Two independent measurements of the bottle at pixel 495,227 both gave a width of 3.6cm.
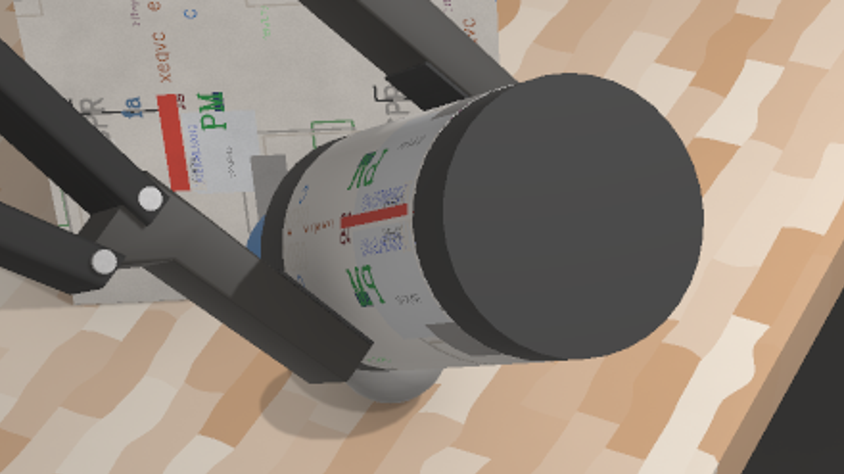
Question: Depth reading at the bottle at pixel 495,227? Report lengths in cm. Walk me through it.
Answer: True size: about 3.6 cm, as given
Edge pixels: (440, 108), (518, 363)
Size in the image = sqrt((518 - 440)^2 + (363 - 108)^2) = 267 px
Focal length: about 2660 px
Distance from the camera = focal length * true size / size in the image = 2660 * 3.6 / 267 = 35.9 cm
